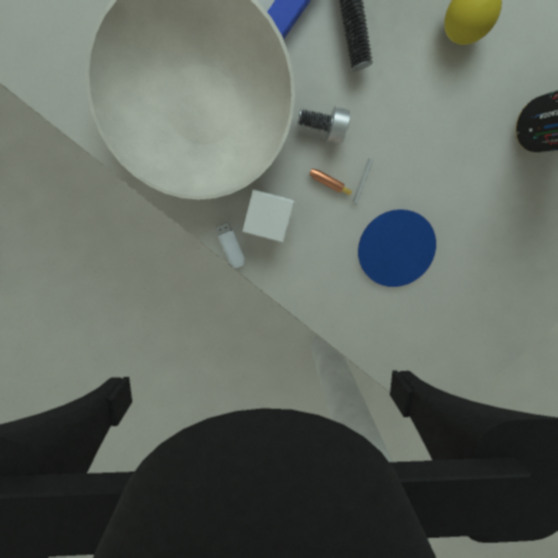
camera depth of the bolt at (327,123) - 302 millimetres
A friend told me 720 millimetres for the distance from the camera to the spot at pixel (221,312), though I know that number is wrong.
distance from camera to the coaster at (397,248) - 356 millimetres
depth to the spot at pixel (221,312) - 1031 millimetres
